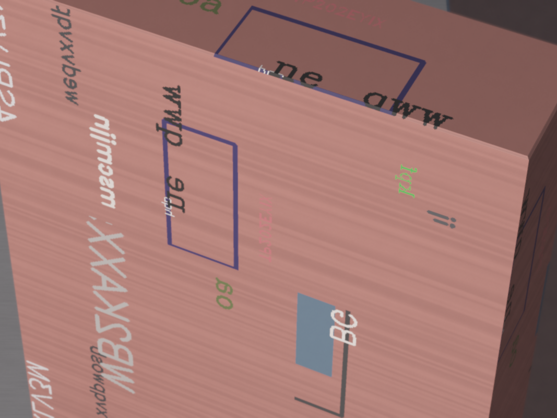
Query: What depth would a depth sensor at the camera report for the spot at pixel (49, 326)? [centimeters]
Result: 71.2
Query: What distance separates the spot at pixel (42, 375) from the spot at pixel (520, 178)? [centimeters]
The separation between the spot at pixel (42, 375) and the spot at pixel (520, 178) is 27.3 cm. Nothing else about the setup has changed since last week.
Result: 27.3
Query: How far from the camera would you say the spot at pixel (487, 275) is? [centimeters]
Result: 57.8
